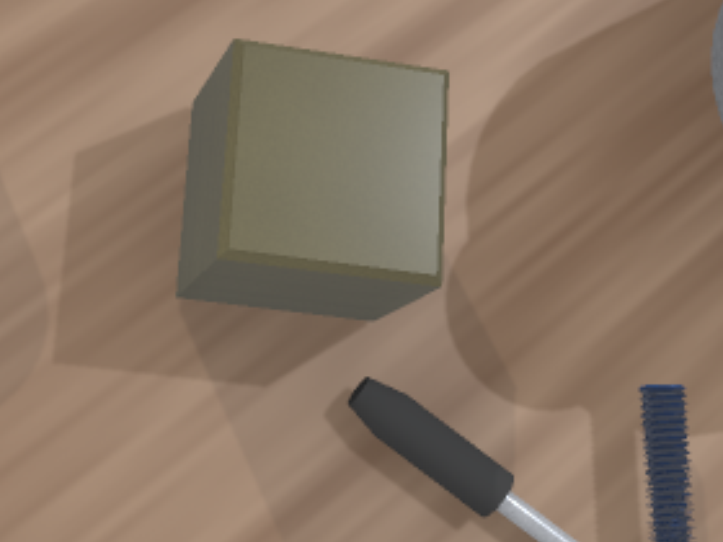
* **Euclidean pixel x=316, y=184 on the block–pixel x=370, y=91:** 1.8 centimetres
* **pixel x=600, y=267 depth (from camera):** 26.9 centimetres
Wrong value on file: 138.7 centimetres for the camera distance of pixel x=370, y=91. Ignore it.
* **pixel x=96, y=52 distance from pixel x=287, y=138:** 5 centimetres
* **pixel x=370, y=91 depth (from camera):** 22.3 centimetres
